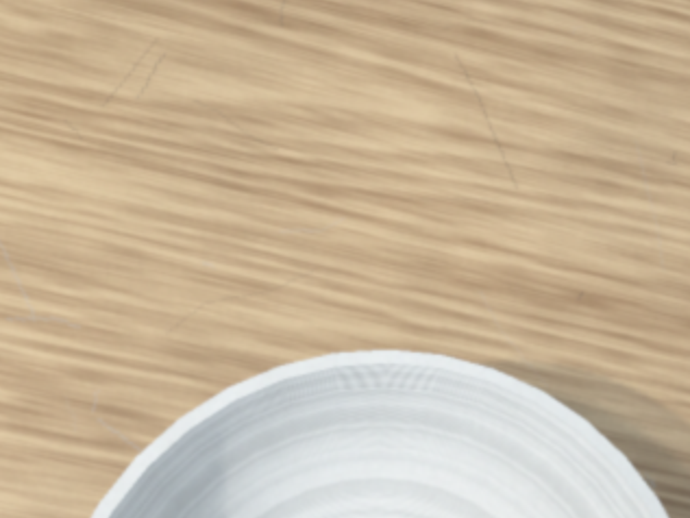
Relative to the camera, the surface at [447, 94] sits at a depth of 33.2 cm.
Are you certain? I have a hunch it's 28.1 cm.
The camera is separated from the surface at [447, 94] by 33.2 cm.
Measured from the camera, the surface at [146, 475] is 23.1 cm away.
